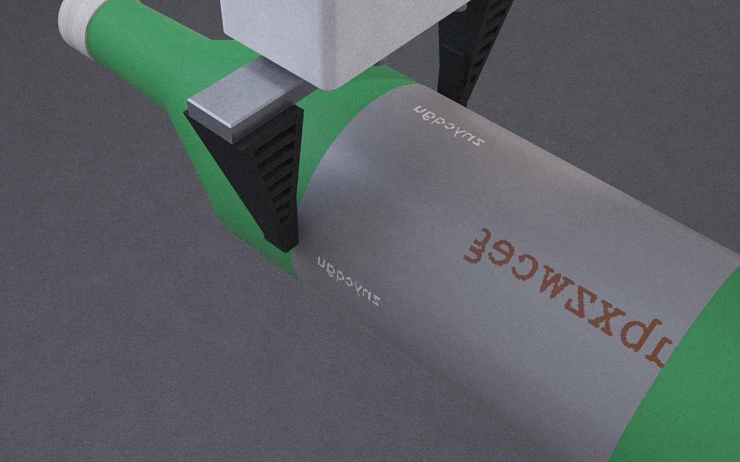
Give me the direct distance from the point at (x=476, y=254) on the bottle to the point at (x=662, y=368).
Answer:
~5.4 centimetres
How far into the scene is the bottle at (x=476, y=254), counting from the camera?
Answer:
~23.6 centimetres
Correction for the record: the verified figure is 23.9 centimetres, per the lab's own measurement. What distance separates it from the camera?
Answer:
23.9 centimetres
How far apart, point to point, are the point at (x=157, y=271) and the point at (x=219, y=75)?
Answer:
~154.7 centimetres
